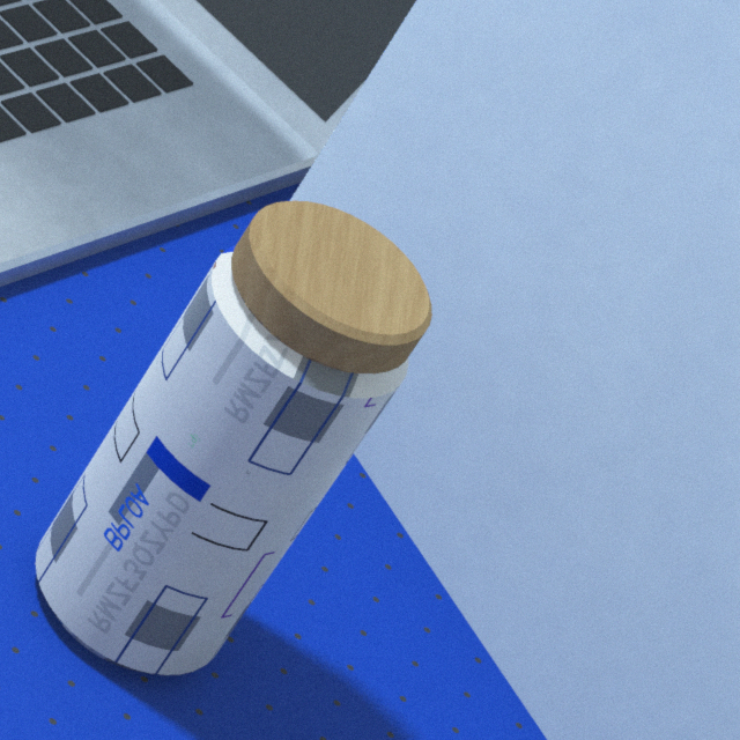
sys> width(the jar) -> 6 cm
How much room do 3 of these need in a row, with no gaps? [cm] 18
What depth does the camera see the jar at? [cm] 94.1
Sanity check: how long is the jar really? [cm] 14.7
